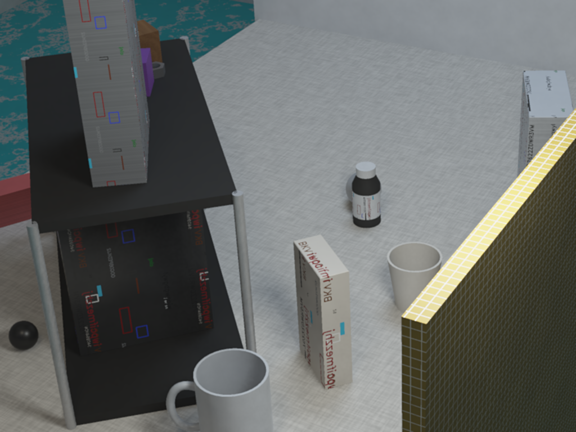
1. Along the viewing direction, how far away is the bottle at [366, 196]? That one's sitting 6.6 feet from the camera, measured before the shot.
6.6 feet
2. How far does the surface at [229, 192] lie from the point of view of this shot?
about 5 feet
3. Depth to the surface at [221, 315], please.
about 6 feet
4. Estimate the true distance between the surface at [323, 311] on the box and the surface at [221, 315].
about 0.9 feet
